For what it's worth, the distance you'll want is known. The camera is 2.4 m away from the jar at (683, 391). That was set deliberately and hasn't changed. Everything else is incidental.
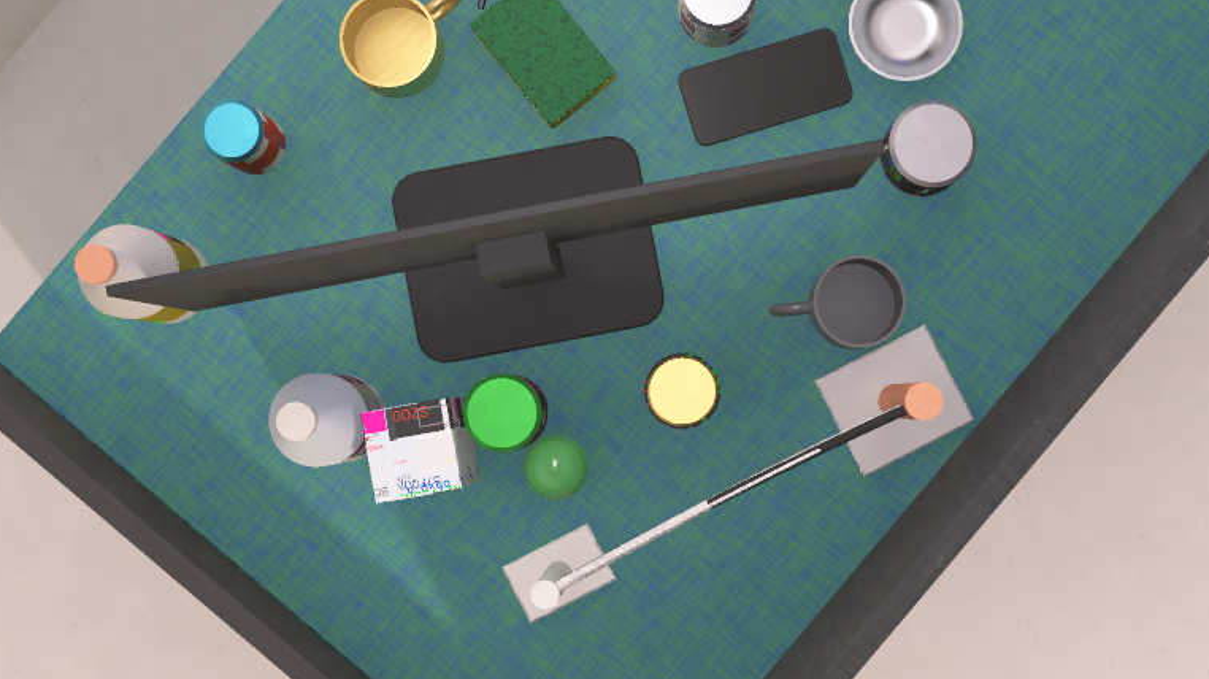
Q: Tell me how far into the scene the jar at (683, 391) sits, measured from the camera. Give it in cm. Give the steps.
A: Distance = 240.0 cm (as stated)
Answer: 240.0 cm
